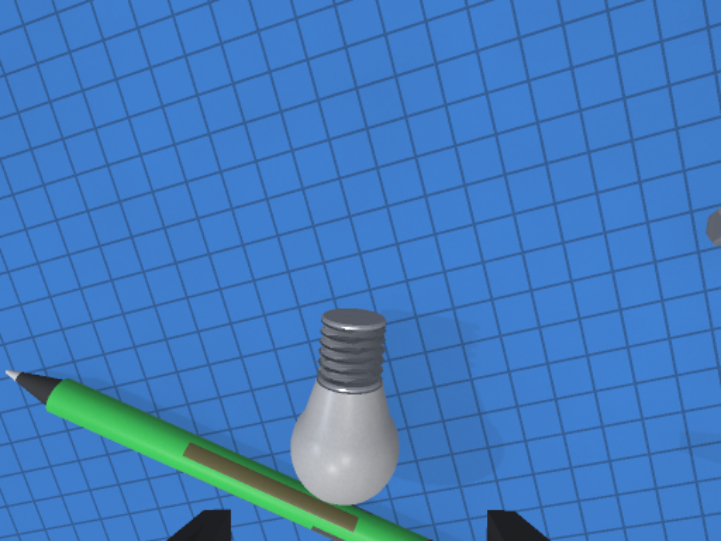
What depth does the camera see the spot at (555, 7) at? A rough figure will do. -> about 12 cm
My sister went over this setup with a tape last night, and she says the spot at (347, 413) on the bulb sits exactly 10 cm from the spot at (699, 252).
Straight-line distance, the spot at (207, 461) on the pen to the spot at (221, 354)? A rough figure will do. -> about 3 cm
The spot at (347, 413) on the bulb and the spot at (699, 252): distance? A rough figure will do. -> 10 cm
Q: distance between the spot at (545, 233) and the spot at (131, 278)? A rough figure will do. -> about 12 cm
